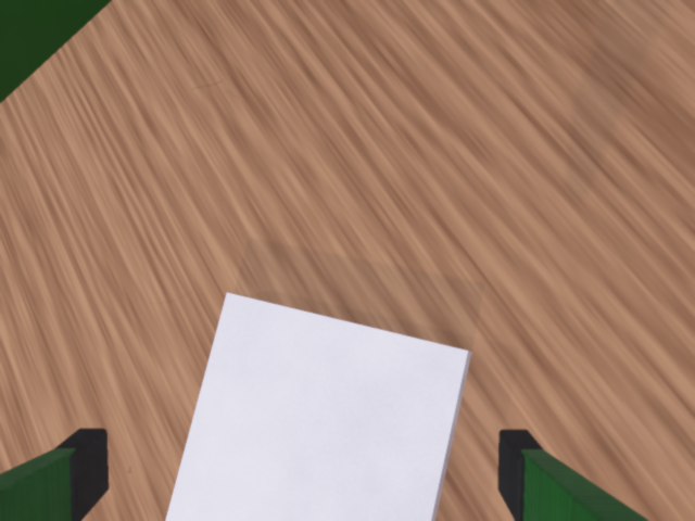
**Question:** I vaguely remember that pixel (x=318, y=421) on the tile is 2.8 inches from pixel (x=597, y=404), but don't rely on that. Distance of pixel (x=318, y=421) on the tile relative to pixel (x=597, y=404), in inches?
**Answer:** 3.1

